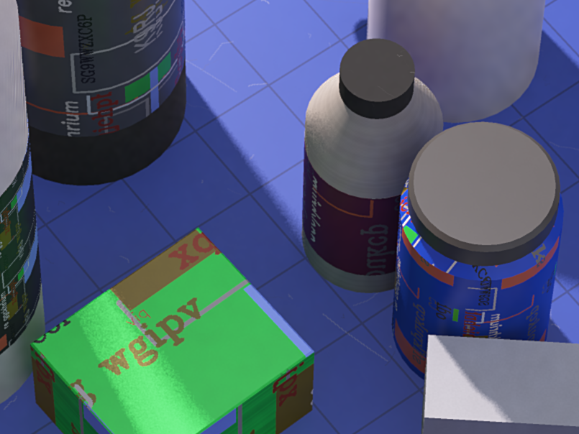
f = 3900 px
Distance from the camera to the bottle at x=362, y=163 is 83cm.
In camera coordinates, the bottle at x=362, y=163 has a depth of 83cm.
